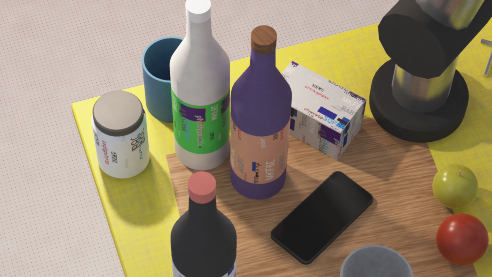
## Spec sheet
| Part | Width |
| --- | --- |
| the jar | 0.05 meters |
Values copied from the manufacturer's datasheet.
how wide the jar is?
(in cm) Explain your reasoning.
Physical span = 5.0 cm (given)
No estimate is needed, so the answer is 5.0 cm.
